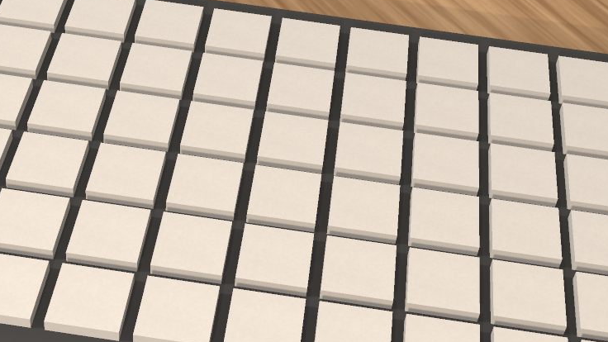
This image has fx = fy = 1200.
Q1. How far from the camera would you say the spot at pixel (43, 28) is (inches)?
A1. 12.5 inches

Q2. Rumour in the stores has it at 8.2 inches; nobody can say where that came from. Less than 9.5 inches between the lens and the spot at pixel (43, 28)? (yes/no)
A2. no

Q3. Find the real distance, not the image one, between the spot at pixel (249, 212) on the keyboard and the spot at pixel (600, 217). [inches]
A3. 3.3 inches

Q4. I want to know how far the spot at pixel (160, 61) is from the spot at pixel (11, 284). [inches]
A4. 3.1 inches

